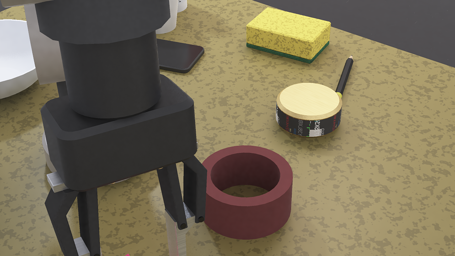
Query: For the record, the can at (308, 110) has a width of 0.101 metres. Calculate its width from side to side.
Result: 0.101 metres
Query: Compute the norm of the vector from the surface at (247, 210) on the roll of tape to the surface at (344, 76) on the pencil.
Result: 0.423 metres
